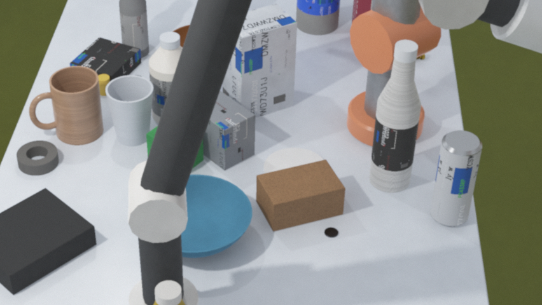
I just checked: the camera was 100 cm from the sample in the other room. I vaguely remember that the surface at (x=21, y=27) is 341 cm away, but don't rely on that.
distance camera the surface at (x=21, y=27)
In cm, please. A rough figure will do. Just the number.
328

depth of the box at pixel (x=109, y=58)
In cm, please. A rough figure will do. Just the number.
169

